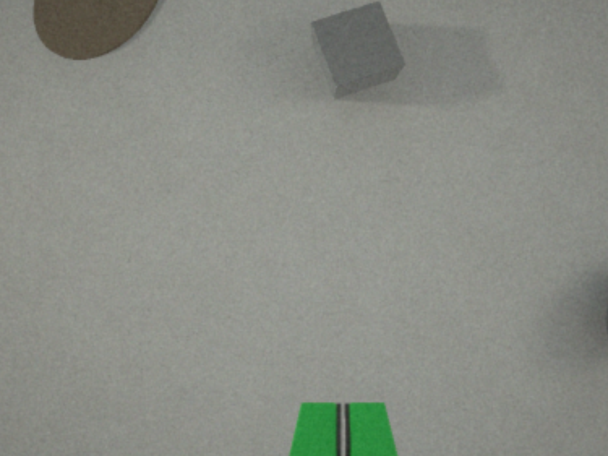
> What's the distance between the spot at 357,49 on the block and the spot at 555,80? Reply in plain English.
Roughly 13.6 cm in a straight line.
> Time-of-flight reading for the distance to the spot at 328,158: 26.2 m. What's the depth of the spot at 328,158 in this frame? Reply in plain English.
26.2 m can't be right. It looks like about 26.2 cm.
